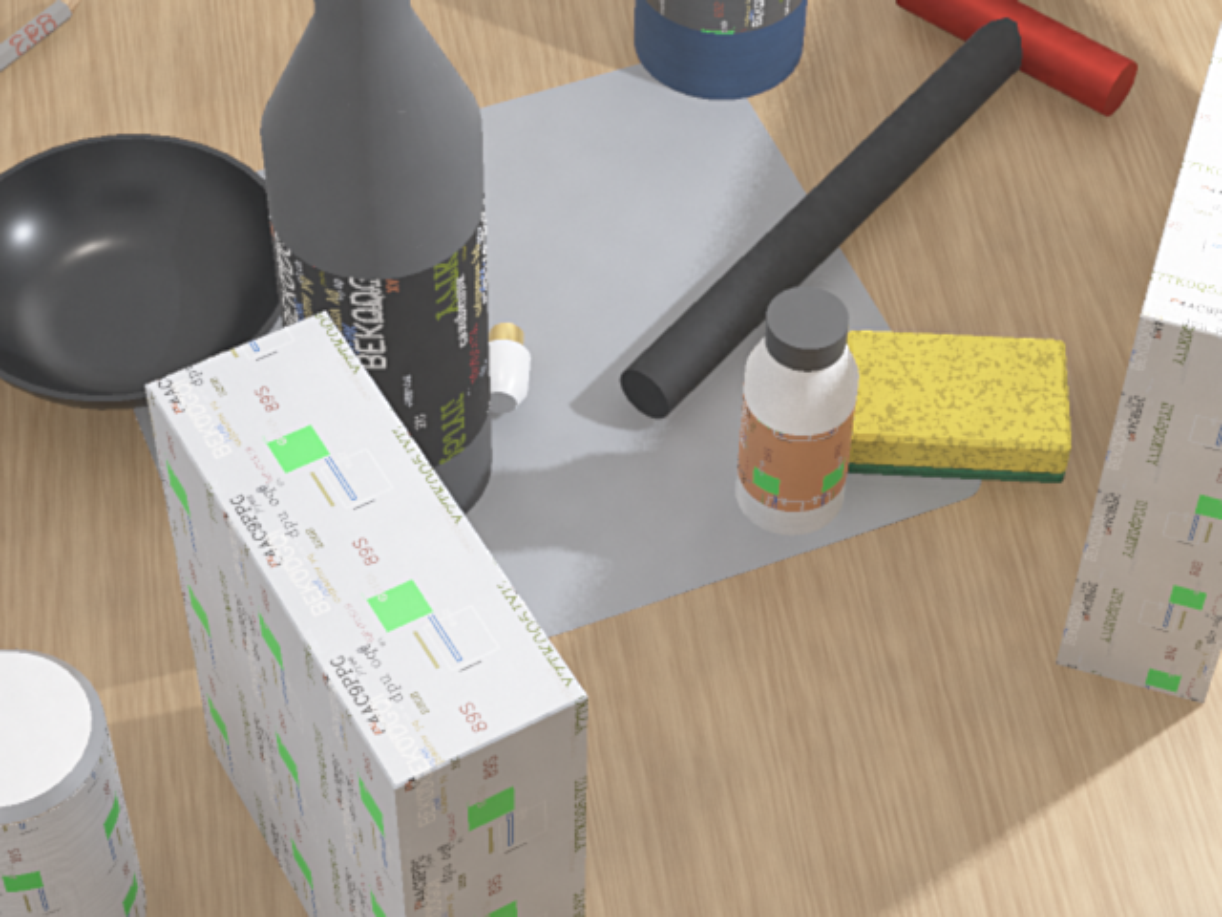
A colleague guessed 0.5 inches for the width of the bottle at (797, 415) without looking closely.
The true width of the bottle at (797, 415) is 1.6 inches.
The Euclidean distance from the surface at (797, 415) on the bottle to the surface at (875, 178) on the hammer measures 7.1 inches.
